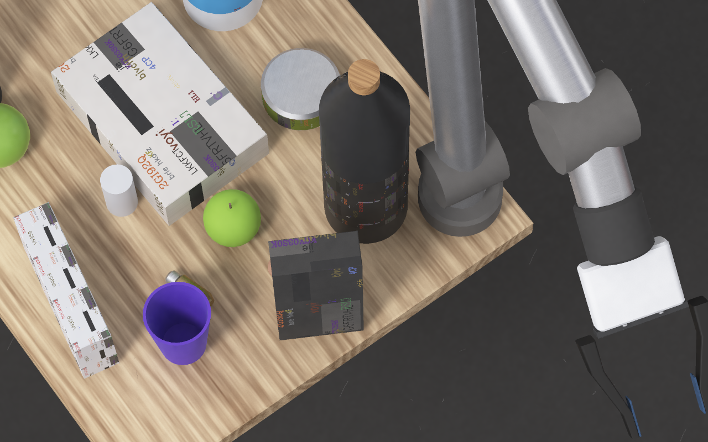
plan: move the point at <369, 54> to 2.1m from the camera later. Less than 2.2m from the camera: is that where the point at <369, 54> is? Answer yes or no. no
